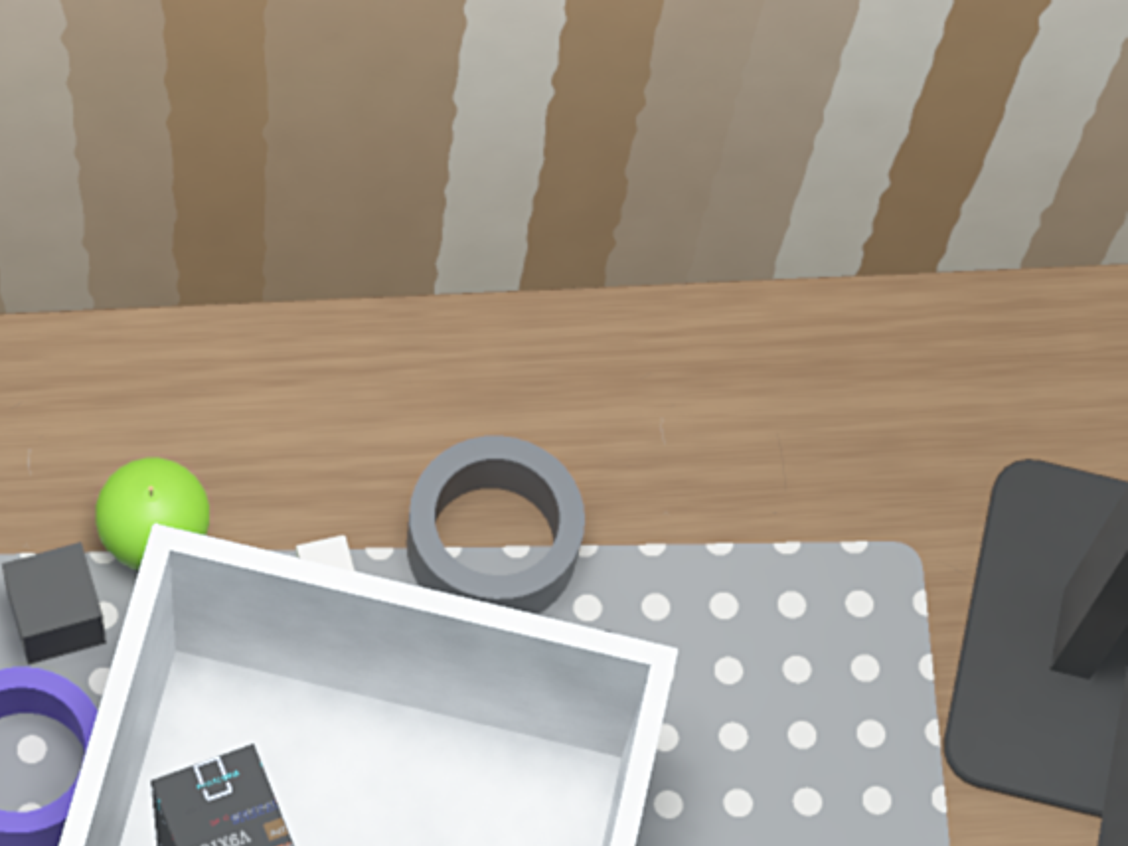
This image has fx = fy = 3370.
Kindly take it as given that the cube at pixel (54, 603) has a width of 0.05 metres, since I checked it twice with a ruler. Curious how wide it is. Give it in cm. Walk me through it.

Real size ≈ 5.0 cm (from the question)
No estimate is needed, so the answer is 5.0 cm.
